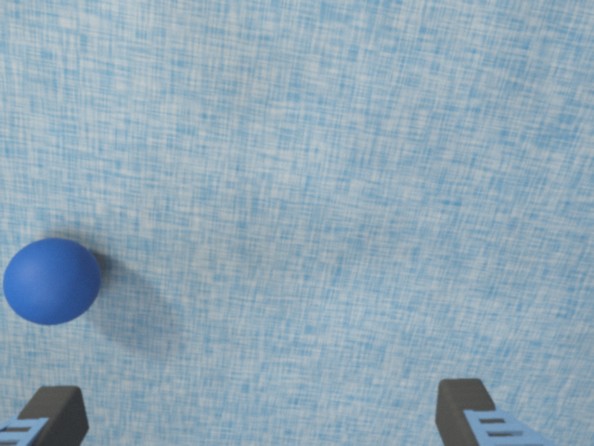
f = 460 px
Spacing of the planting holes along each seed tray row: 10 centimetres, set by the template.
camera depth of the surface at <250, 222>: 24 centimetres
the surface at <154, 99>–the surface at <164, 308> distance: 11 centimetres
